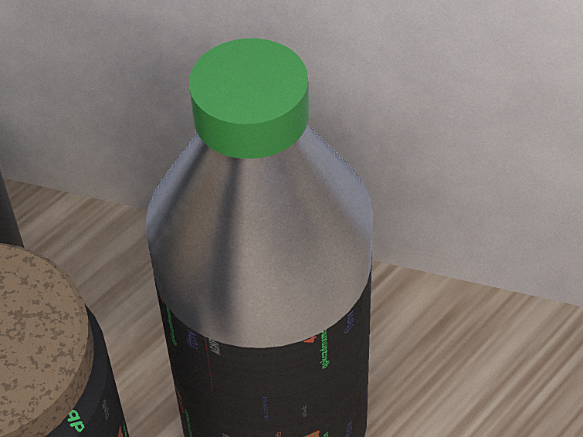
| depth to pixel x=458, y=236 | 49.9 centimetres |
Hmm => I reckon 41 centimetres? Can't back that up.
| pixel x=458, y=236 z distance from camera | 49.9 centimetres |
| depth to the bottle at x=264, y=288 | 35.6 centimetres |
